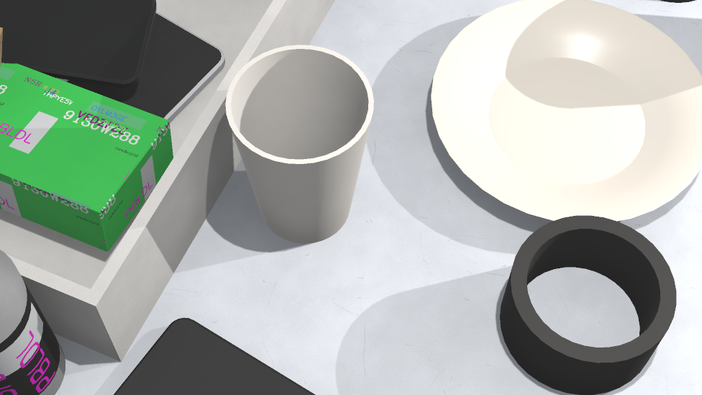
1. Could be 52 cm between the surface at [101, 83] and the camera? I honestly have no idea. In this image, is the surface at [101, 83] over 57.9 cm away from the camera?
Yes
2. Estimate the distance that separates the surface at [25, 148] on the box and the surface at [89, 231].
approx 6.4 cm
